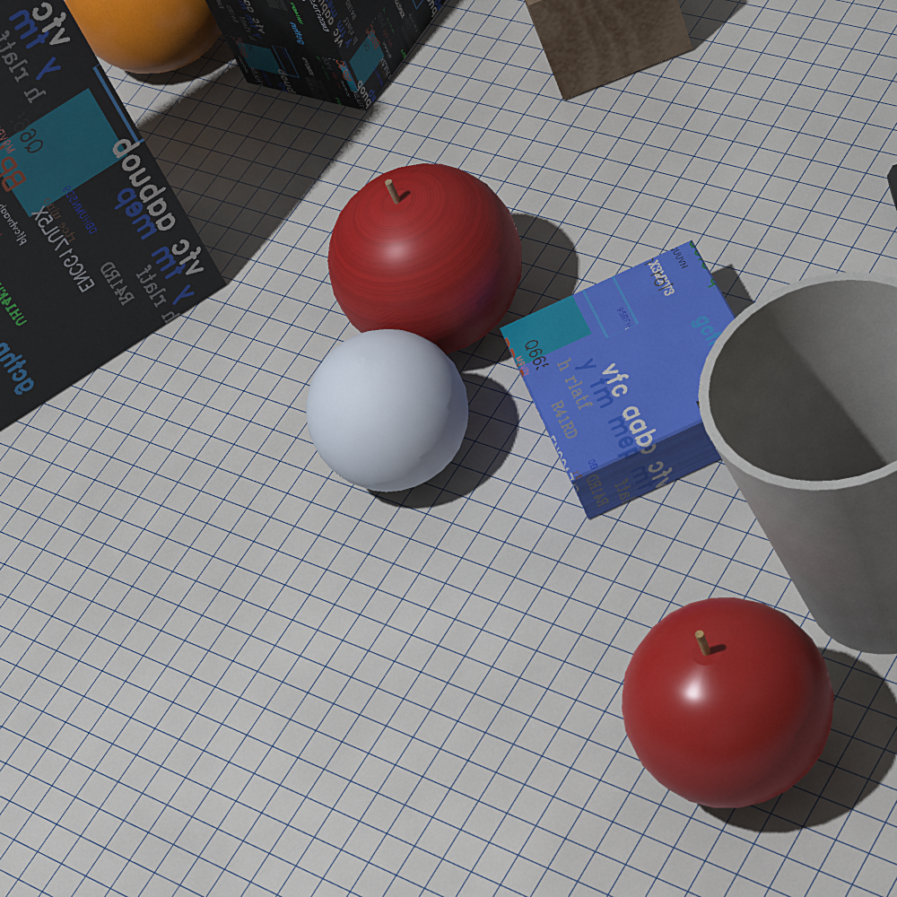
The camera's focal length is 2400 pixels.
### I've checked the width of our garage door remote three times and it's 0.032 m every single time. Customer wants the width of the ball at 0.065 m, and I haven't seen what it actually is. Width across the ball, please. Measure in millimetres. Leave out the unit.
56

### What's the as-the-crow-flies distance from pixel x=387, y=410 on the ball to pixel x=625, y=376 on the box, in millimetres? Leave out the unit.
83

